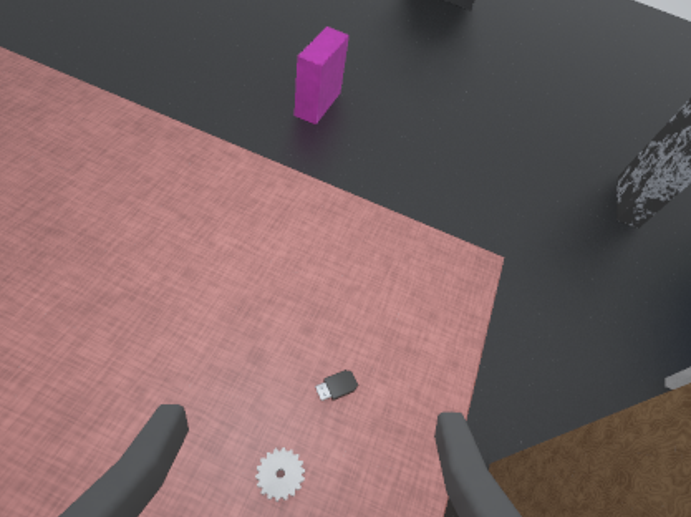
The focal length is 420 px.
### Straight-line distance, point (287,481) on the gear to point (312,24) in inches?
Roughly 102.9 inches in a straight line.

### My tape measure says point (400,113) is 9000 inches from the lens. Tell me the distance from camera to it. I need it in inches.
That 9000 inches doesn't fit this picture. I'd estimate 83.3 inches.

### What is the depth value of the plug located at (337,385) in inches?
Looks like 16.4 inches.

